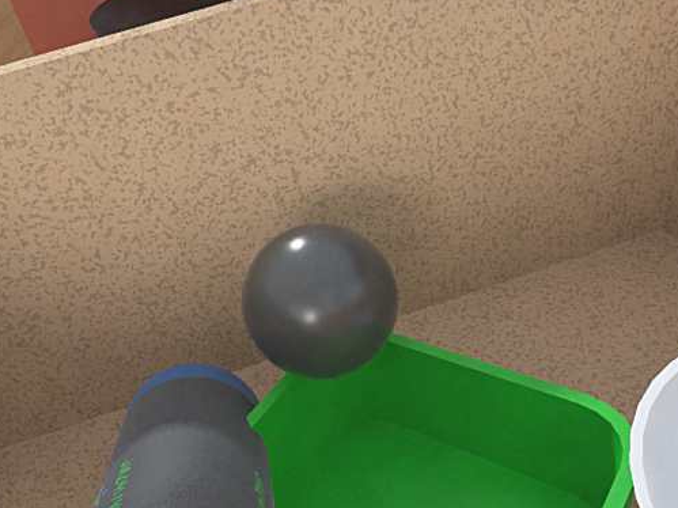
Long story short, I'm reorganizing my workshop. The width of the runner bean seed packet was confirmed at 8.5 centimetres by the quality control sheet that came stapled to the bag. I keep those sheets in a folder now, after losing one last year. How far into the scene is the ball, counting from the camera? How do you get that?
Physical size ~ 5.3 cm
Edges: (242, 300), (398, 300)
Size in the image = 398 - 242 = 156 px
Focal length ~ 700 px
Depth = focal length * physical size / size in the image = 700 * 5.3 / 156 = 23.8 cm
